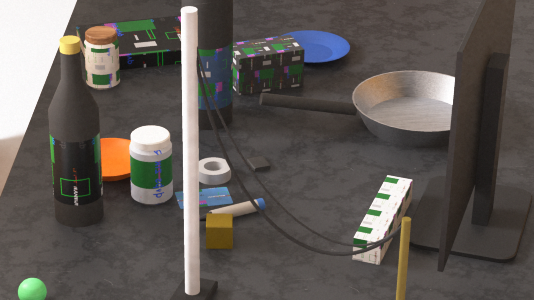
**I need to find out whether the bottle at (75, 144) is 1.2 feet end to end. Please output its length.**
about 1 foot

